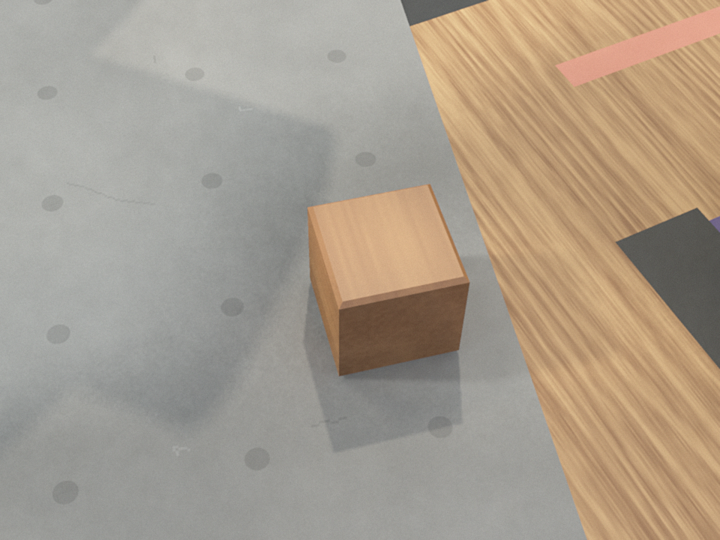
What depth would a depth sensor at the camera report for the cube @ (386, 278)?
27.9 centimeters.
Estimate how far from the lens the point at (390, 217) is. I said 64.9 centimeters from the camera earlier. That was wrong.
29.2 centimeters.
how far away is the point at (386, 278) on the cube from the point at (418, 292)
0.9 centimeters.
